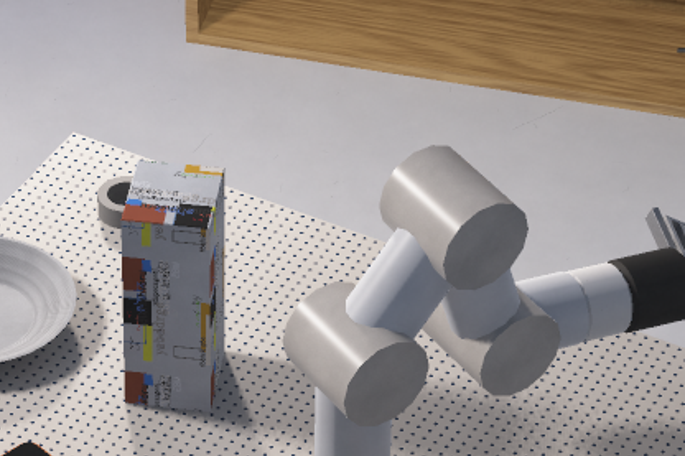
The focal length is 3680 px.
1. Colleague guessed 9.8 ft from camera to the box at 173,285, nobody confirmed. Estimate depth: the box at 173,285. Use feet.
9.3
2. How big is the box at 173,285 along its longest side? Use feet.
0.7
